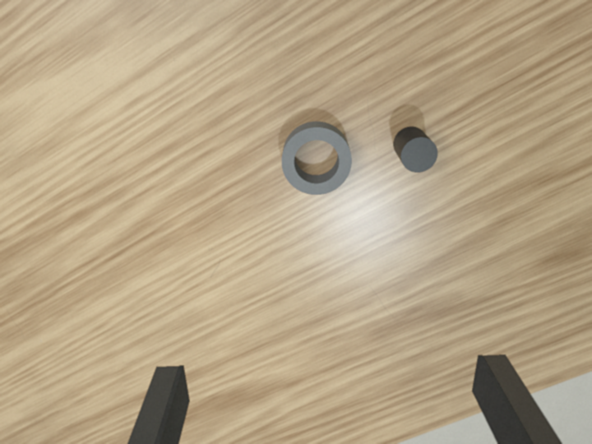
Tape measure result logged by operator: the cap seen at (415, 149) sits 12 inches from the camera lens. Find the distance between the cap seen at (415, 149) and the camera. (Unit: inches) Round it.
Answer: 12 inches
